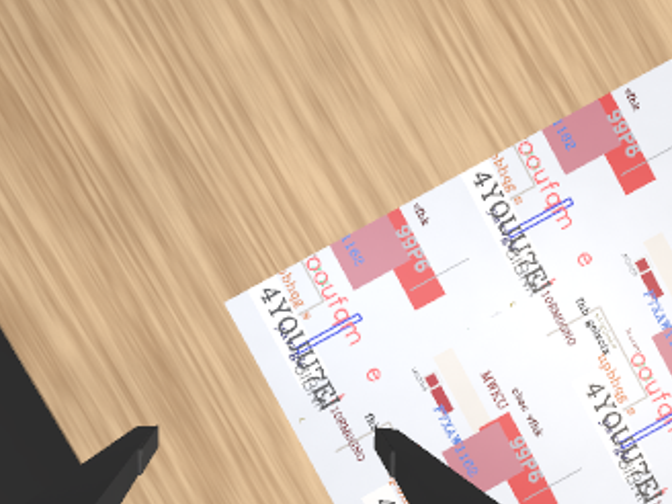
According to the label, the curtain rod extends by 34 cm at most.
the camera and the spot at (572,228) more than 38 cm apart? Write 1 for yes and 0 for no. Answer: 0
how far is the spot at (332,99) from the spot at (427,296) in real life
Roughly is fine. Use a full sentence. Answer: A string stretched from the spot at (427,296) to the spot at (332,99) would measure 11 cm.
